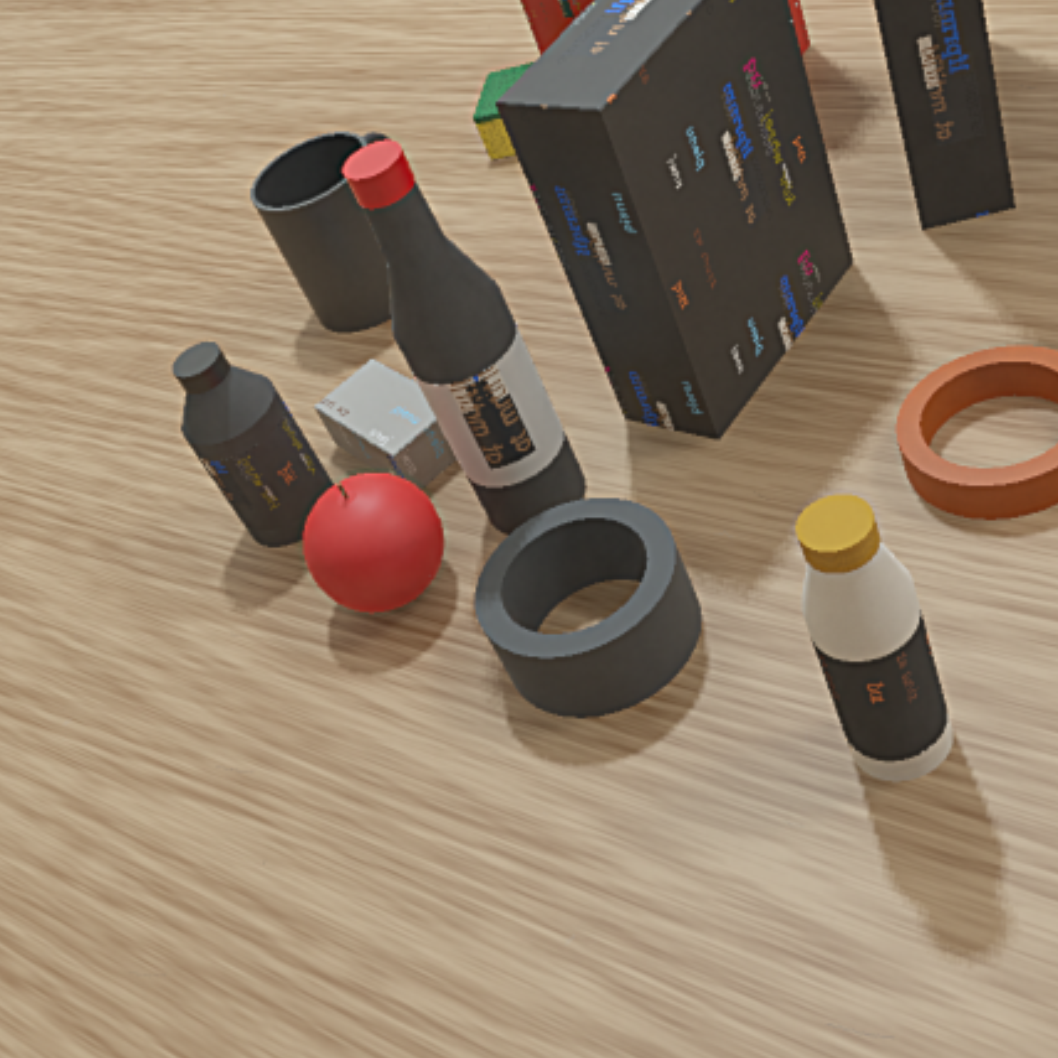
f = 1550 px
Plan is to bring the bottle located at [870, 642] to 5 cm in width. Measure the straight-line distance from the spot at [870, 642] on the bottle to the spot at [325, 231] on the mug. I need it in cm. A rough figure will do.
54 cm
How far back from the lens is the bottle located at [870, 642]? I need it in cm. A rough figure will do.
61 cm
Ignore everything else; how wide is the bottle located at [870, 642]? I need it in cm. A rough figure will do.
4 cm
